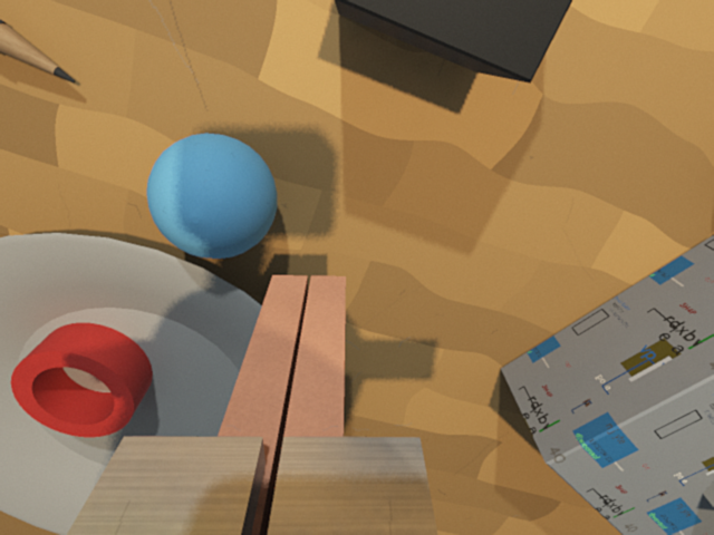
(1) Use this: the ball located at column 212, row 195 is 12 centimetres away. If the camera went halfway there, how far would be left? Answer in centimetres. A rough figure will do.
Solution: 6 centimetres
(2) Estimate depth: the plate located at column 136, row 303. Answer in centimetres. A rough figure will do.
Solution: 17 centimetres
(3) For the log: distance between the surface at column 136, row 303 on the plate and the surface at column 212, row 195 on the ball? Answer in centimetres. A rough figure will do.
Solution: 8 centimetres
